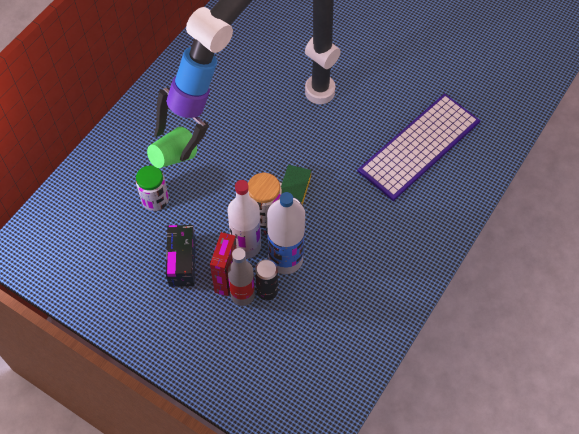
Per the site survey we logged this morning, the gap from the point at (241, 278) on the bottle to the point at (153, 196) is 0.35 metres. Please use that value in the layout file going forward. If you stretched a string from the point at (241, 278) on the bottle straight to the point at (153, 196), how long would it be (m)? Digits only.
0.35

